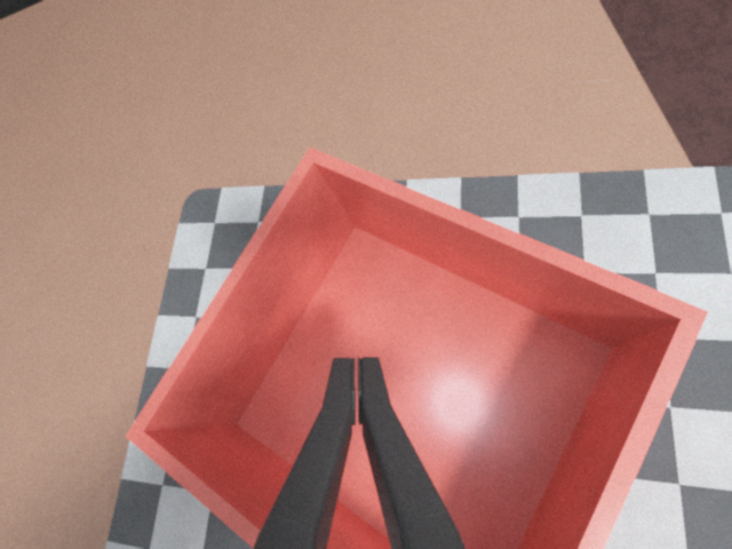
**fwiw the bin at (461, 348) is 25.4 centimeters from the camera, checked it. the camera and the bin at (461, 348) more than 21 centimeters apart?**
Yes

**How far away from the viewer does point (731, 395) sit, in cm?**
About 21.9 centimeters

